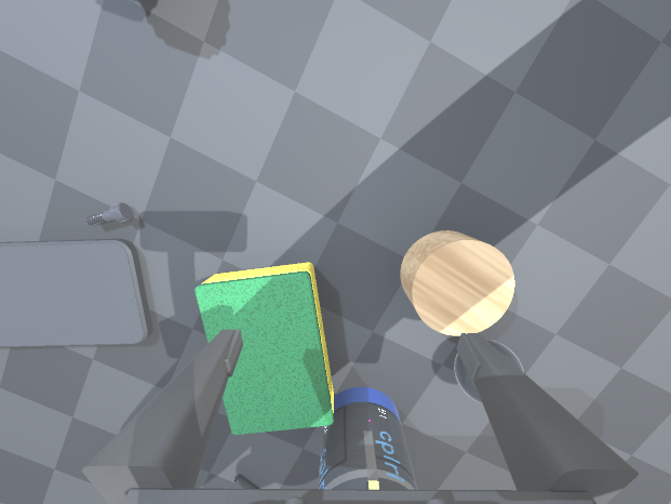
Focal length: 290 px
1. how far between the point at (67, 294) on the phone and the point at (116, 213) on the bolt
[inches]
2.7
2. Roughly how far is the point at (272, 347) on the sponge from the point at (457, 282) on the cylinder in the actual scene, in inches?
4.5
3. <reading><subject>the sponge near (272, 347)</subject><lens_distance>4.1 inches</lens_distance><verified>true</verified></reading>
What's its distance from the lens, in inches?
4.1
